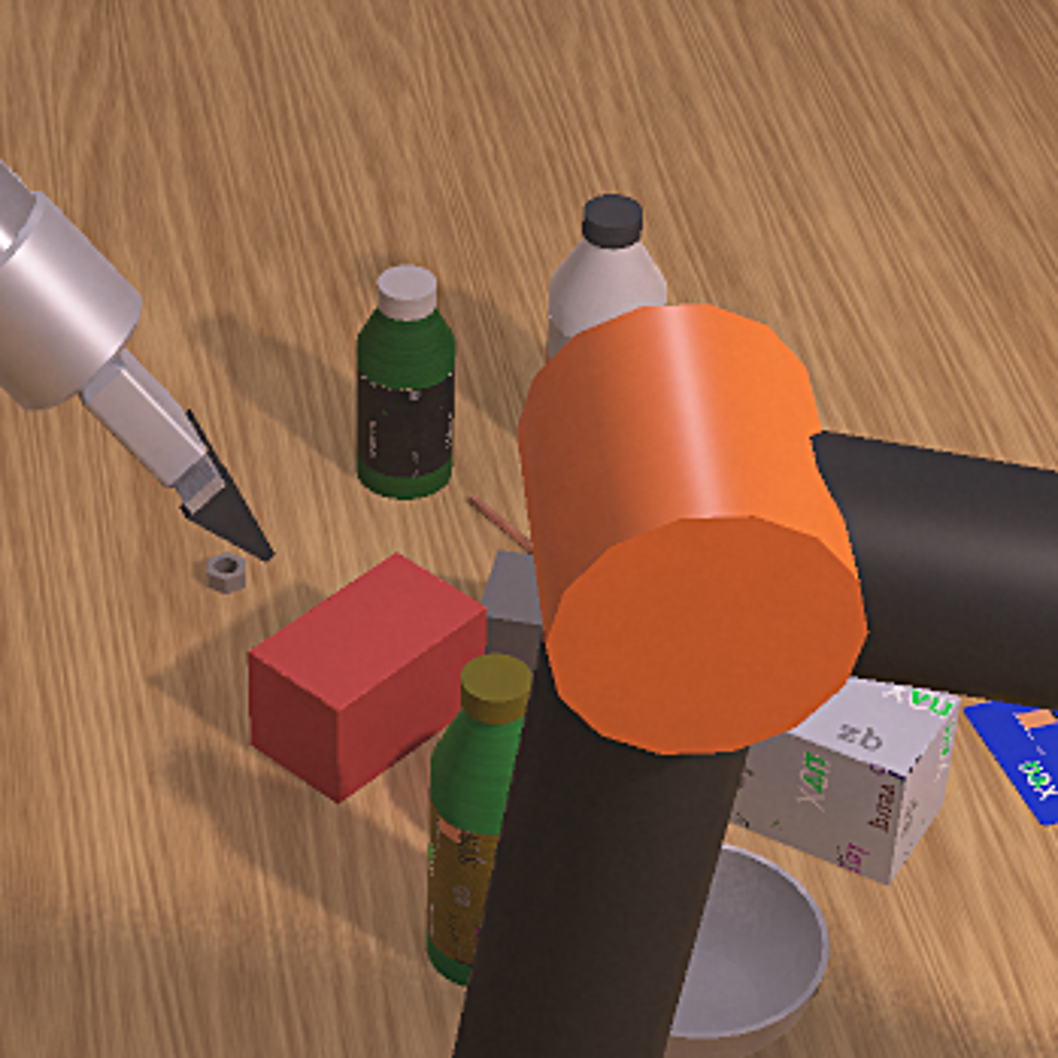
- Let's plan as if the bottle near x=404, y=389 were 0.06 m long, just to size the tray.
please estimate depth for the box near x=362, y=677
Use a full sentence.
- The z-distance from the camera to the box near x=362, y=677 is 1.52 m.
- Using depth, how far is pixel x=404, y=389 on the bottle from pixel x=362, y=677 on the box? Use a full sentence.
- The vector from pixel x=404, y=389 on the bottle to pixel x=362, y=677 on the box has a length of 0.21 m.
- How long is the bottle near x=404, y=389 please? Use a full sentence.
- The span of the bottle near x=404, y=389 along its longest direction is 0.13 m.
